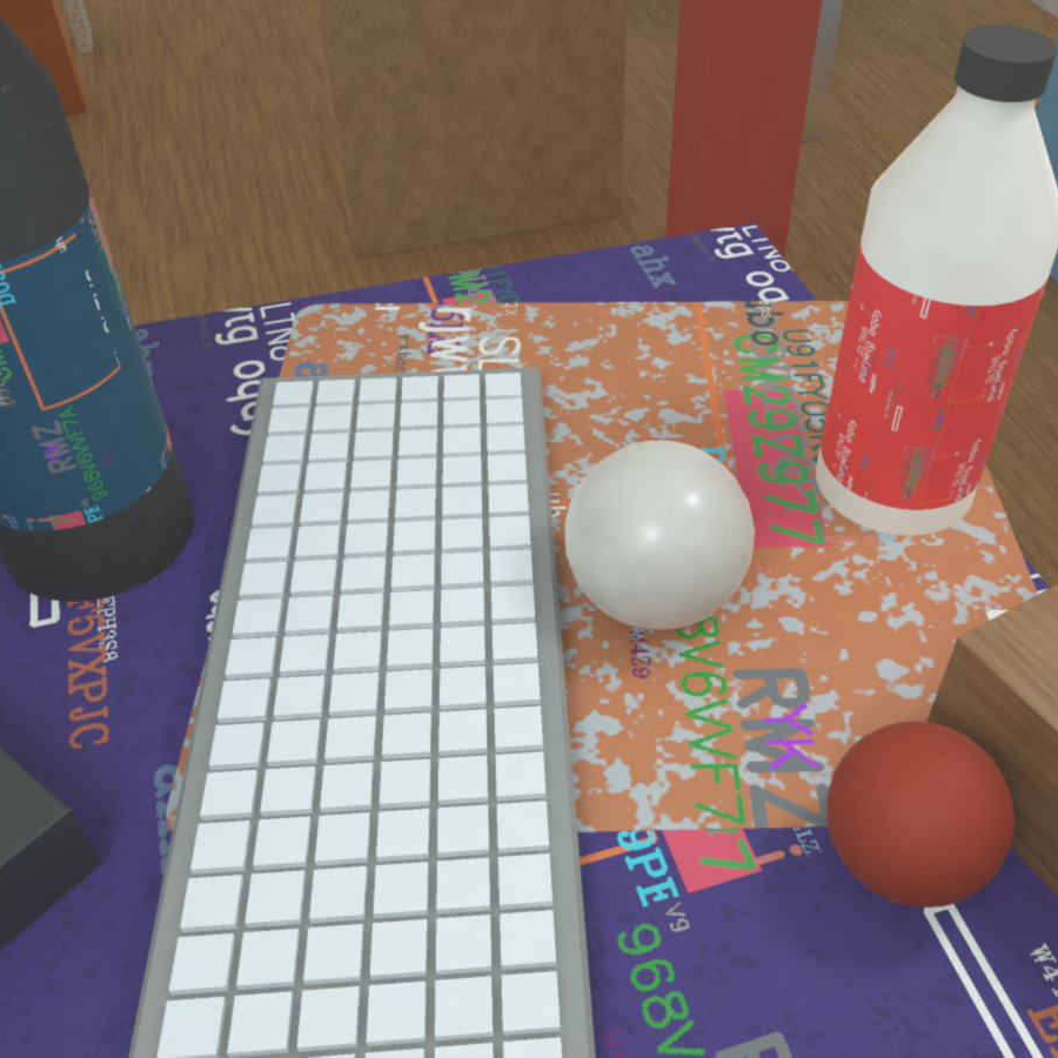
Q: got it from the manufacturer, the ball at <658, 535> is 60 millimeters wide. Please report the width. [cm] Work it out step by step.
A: Actual size ≈ 6.0 cm (your figure)
Answer: 6.0 cm
